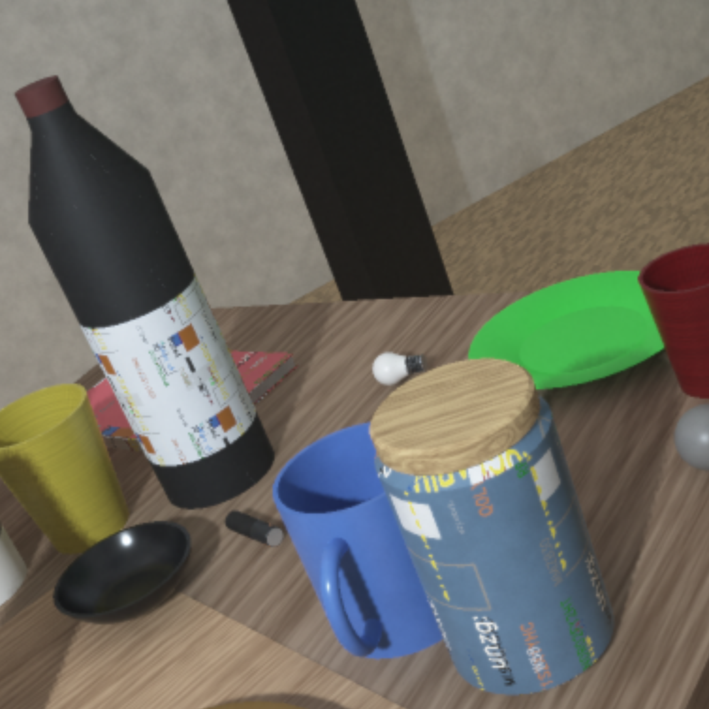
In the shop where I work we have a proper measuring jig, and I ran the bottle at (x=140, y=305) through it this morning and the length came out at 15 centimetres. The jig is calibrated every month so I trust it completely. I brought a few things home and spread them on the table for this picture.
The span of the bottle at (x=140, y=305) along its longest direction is 15 centimetres.
